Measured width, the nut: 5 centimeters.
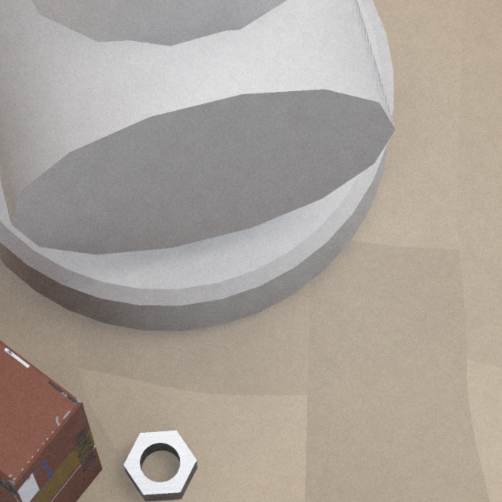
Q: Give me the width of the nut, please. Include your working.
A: Real size = 5.0 cm (as stated)
No estimate is needed, so the answer is 5.0 cm.
